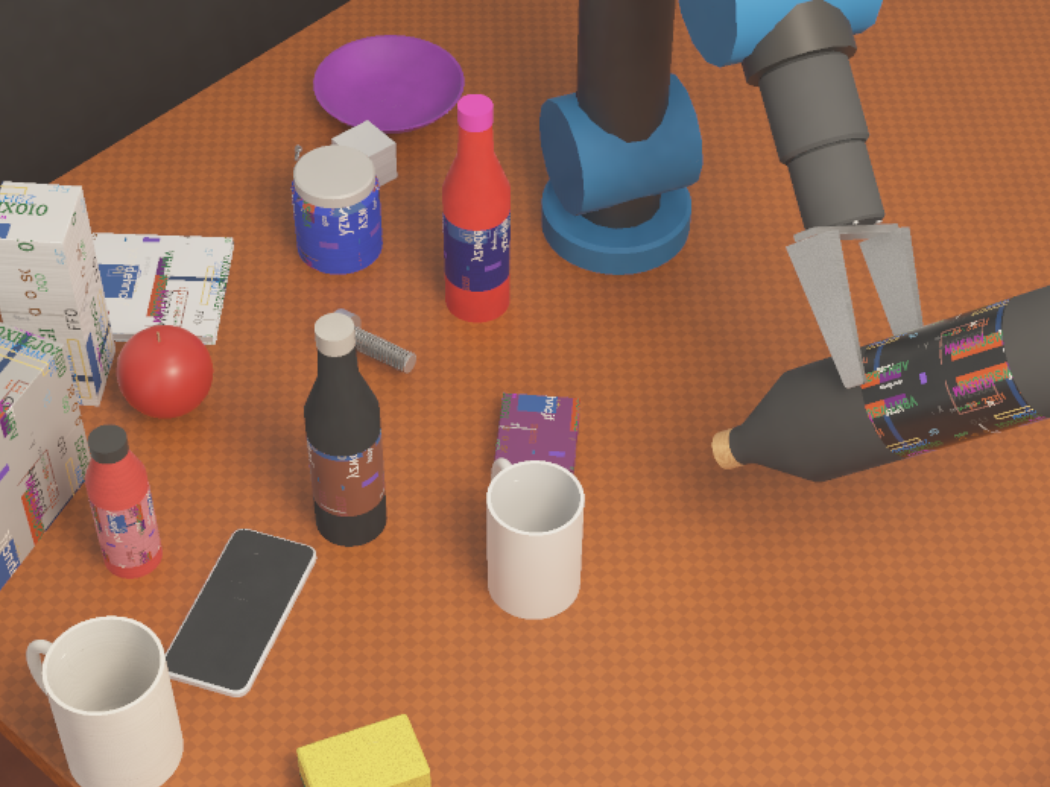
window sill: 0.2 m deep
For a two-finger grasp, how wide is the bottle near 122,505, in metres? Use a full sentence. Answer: The span of the bottle near 122,505 from edge to edge is 0.05 m.
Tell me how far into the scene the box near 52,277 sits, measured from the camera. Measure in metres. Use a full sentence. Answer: Along the camera's viewing axis, the box near 52,277 is 1.66 m out.
